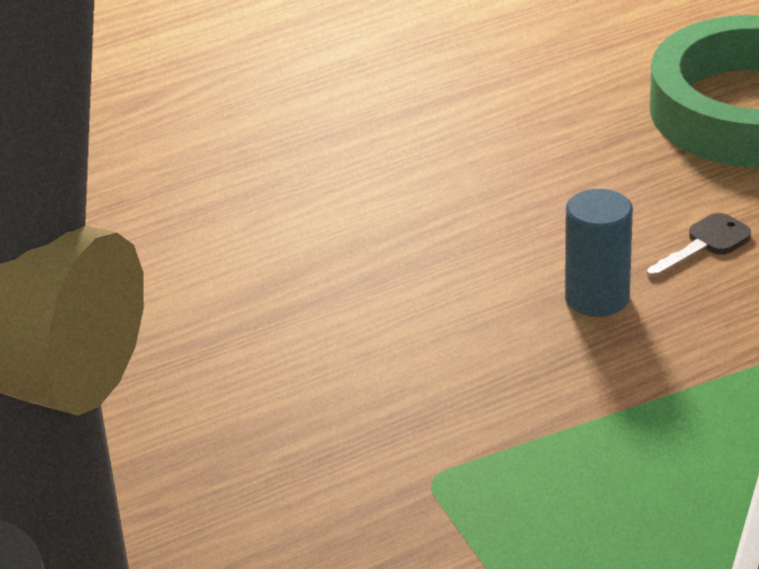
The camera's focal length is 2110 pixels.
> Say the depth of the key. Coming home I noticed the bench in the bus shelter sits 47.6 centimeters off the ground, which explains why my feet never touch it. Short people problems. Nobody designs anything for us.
94.2 centimeters
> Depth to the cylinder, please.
88 centimeters
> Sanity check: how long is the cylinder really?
5.4 centimeters
